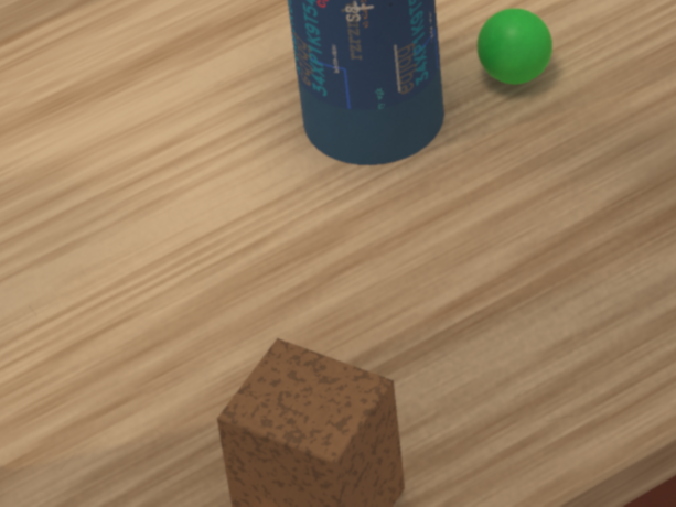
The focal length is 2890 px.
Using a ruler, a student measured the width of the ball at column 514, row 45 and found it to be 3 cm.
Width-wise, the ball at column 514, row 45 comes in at 3 cm.
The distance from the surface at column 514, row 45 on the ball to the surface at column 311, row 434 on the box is 24 cm.
